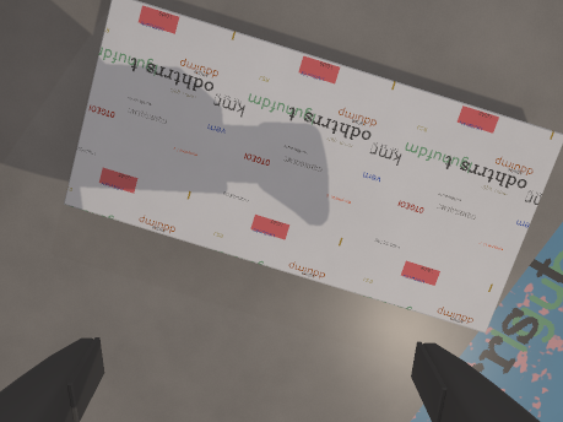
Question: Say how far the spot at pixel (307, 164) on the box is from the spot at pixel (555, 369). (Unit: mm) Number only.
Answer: 201

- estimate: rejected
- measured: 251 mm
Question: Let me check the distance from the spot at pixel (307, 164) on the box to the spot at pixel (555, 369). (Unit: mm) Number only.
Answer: 251

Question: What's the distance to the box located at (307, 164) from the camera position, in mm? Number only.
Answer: 266

